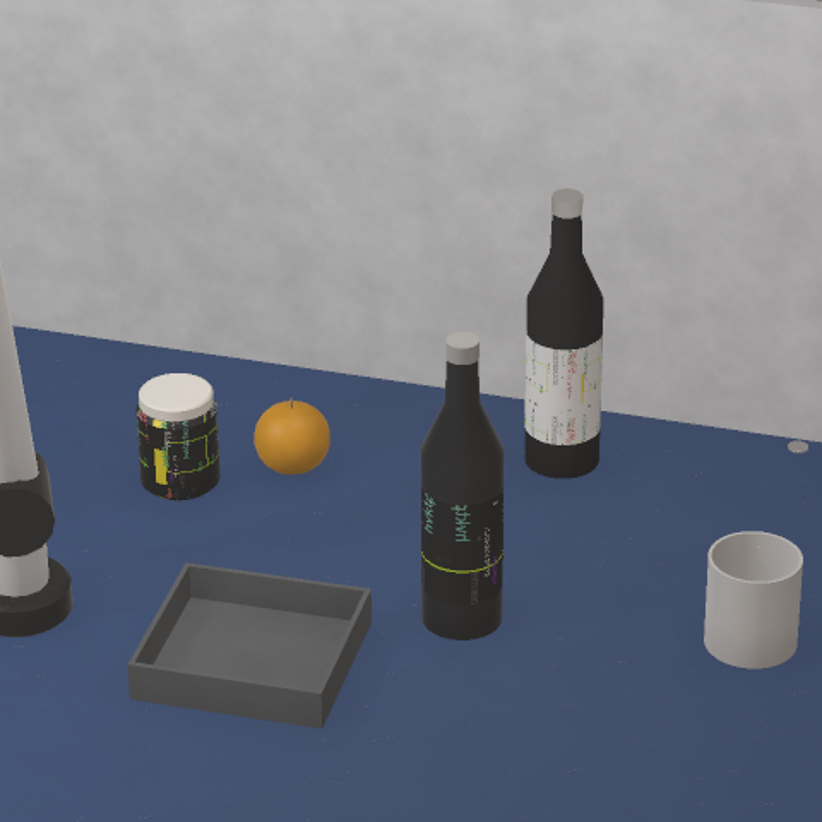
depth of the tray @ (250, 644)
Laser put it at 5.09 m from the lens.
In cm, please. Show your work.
Distance from the camera = 509.0 cm, as given
So the depth is 509.0 cm.
